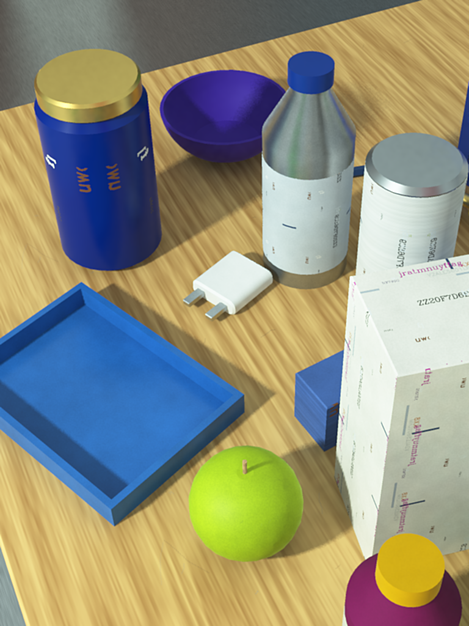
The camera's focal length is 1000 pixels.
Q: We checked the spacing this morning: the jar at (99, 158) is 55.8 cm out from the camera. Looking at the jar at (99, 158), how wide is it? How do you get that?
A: Depth = 55.8 cm (from the question)
Endpoints: (46, 165), (153, 154)
Size in pixels = √((153 − 46)² + (165 − 154)²) = 108 px
True size = depth × size in pixels / focal length = 55.8 × 108 / 1000 = 6.0 cm
